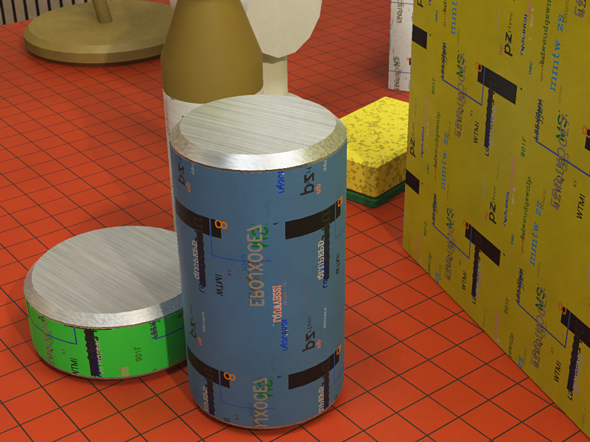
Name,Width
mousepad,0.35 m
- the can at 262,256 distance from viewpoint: 0.35 m.
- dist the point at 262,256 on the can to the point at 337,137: 0.05 m.
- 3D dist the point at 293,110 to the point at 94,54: 0.44 m.
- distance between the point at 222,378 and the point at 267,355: 0.02 m.
